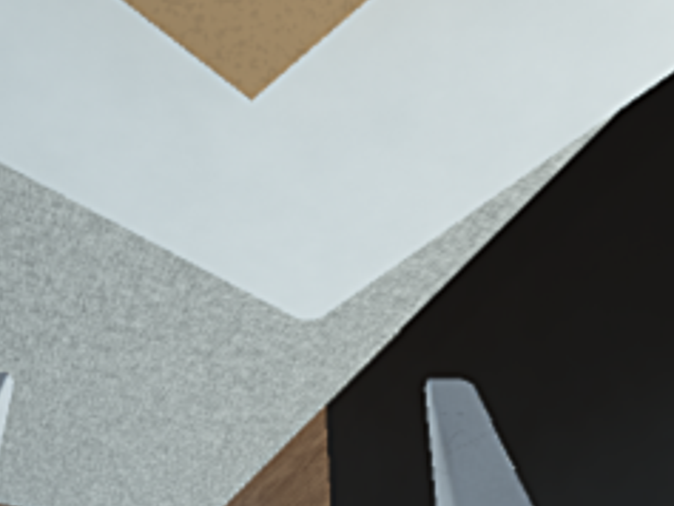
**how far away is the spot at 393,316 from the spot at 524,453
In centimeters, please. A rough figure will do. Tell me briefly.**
Roughly 27 centimetres.

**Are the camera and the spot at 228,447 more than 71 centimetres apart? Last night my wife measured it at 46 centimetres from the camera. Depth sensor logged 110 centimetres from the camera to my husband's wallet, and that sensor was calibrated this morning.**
No

